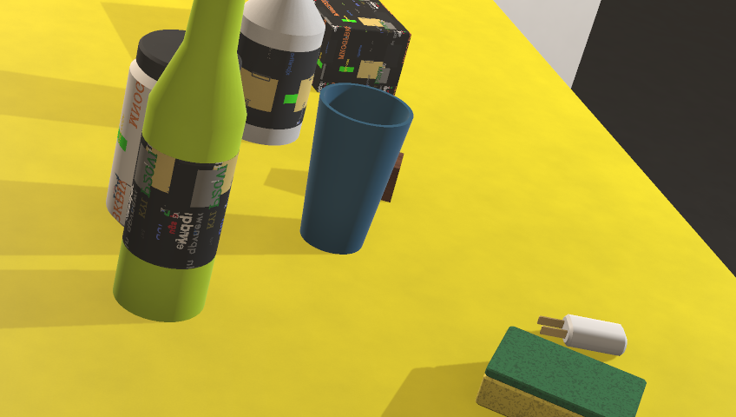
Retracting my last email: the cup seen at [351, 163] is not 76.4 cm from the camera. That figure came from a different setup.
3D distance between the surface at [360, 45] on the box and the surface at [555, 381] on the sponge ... 46.7 cm.
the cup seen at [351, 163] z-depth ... 94.9 cm.
